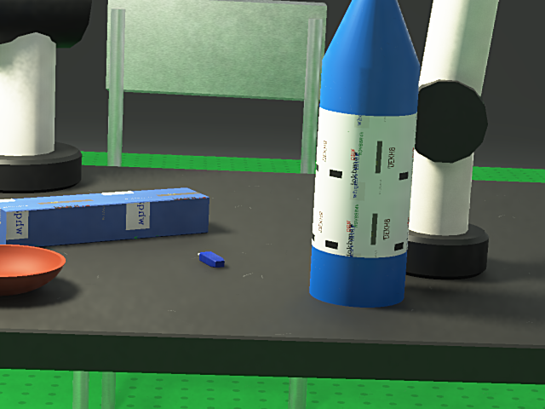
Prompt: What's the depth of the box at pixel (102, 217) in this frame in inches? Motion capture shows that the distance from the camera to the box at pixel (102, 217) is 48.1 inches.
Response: The depth is 48.1 inches.

